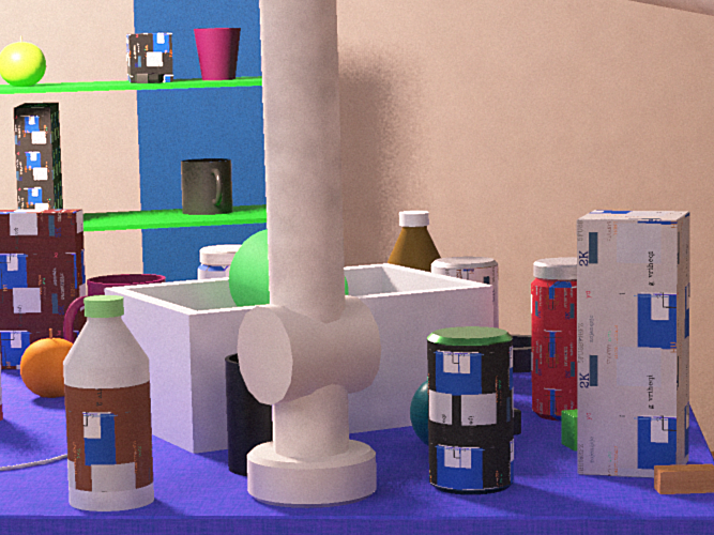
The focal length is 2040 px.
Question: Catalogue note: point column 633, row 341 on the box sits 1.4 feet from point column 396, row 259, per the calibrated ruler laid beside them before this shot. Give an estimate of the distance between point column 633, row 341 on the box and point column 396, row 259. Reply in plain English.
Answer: Straight line: 1.4 feet.

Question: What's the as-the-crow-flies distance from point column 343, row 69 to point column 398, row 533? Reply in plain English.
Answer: Straight line: 10.5 feet.

